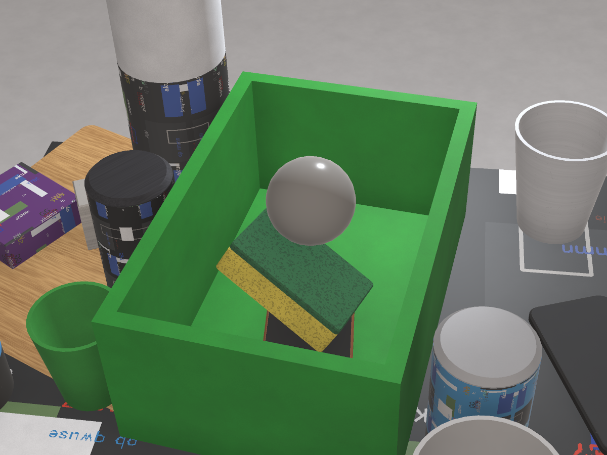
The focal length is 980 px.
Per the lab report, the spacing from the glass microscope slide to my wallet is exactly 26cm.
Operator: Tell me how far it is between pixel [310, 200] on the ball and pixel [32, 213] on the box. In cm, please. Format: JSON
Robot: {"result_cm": 28}
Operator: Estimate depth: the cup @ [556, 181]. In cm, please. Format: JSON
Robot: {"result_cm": 79}
